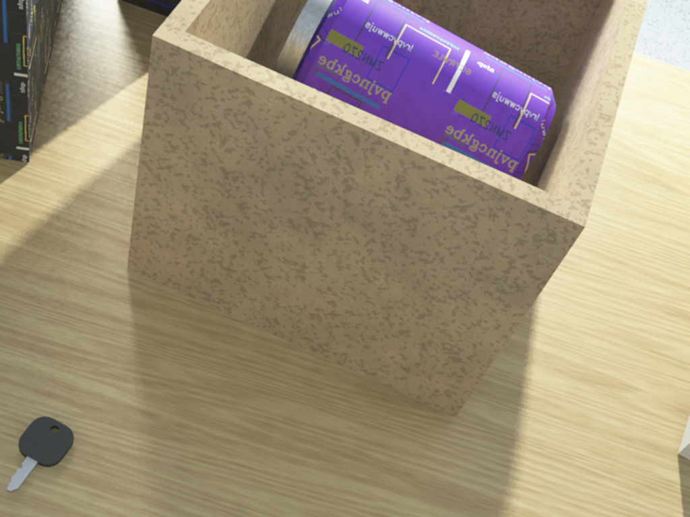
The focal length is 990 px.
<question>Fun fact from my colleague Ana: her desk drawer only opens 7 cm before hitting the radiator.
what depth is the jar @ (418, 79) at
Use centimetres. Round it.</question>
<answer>52</answer>
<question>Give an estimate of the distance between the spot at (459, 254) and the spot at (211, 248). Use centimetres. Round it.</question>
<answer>14</answer>
